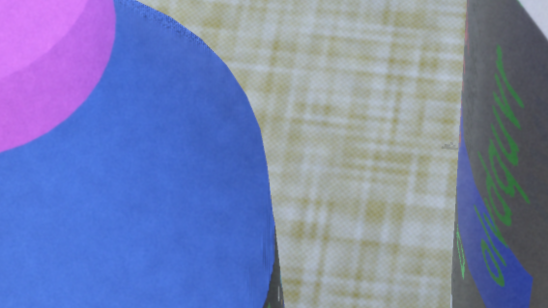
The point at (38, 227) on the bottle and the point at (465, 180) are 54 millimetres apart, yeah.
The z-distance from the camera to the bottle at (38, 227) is 171 millimetres.
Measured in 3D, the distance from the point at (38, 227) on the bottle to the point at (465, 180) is 54 millimetres.
